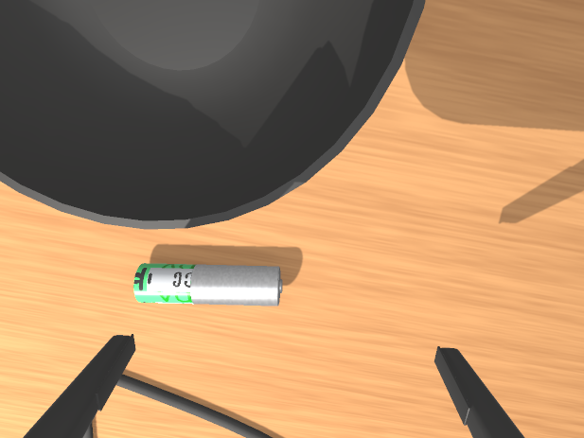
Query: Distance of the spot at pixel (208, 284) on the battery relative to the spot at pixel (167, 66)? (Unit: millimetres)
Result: Just about 91 mm.
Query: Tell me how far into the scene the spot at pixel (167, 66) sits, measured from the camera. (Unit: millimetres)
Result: Its depth is about 146 mm.
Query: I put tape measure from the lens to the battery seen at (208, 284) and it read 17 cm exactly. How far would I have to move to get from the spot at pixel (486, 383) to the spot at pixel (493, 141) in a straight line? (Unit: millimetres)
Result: Straight line: 134 mm.
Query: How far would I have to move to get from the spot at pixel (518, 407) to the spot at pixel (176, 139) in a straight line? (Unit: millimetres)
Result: It comes to 229 mm.
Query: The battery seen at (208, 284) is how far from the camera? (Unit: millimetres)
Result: 170 mm, as you mentioned.
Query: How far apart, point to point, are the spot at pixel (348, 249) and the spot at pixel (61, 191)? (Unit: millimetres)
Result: 119 mm
